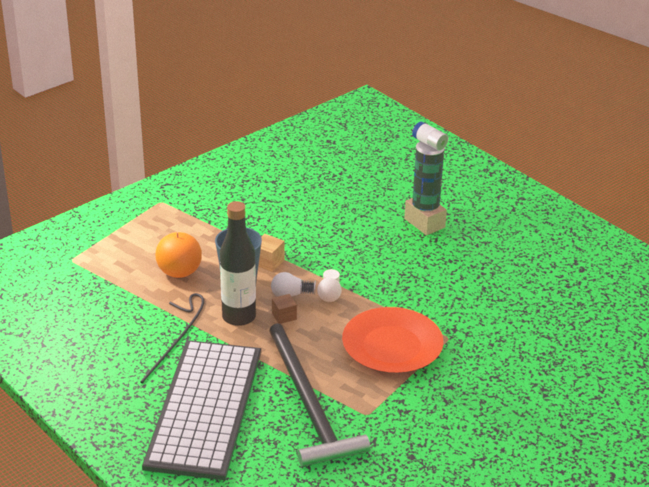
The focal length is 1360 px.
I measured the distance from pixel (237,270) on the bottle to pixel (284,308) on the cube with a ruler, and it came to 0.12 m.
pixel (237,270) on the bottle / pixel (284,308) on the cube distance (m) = 0.12
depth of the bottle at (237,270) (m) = 2.31
